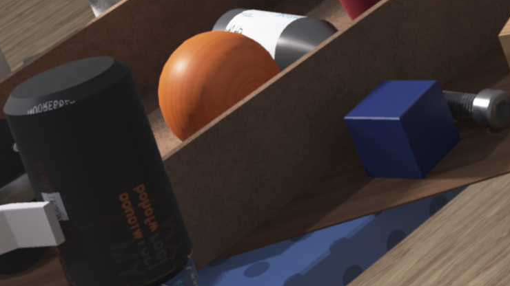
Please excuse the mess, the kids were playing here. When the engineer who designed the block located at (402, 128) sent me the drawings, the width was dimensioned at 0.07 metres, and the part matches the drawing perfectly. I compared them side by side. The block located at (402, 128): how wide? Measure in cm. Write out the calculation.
Actual span ≈ 7.0 cm (as stated)
No estimate is needed, so the answer is 7.0 cm.
